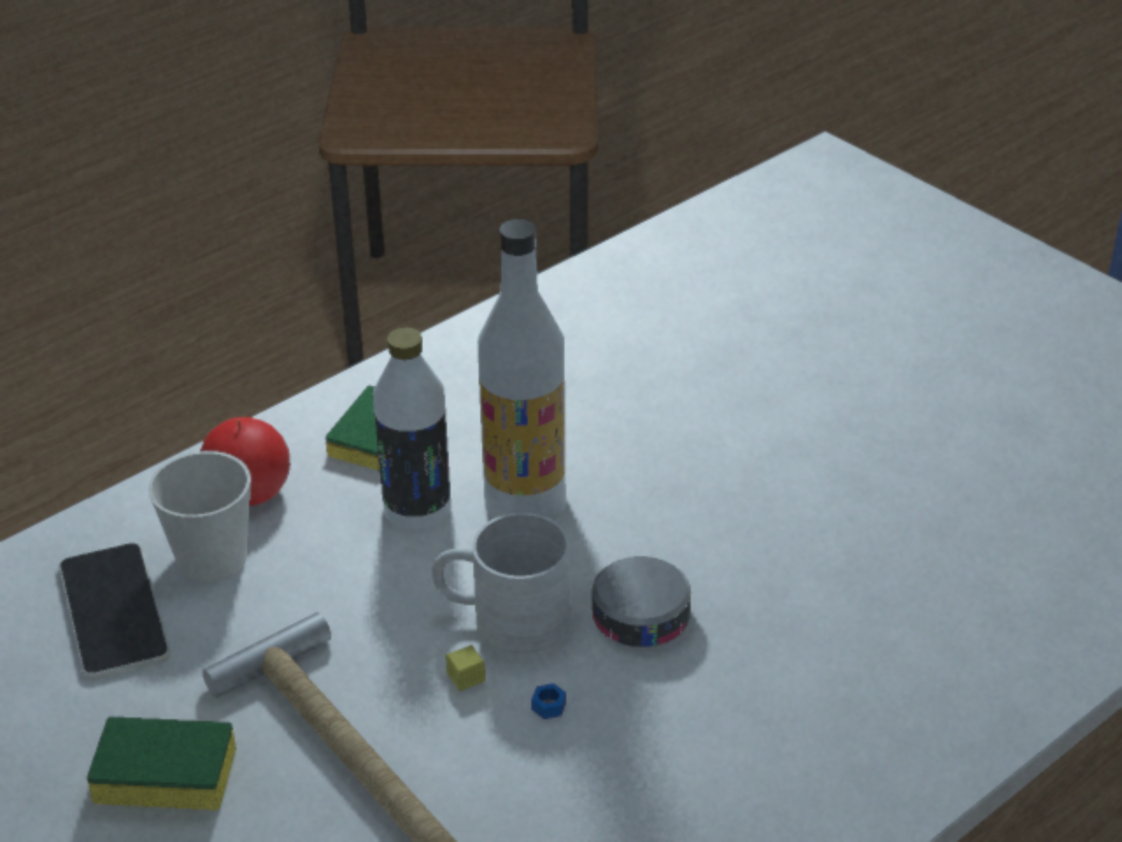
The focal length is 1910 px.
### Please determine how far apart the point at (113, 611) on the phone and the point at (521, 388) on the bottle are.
about 0.4 meters

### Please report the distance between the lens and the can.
about 1.62 meters

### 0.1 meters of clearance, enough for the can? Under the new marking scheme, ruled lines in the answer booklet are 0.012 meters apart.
yes

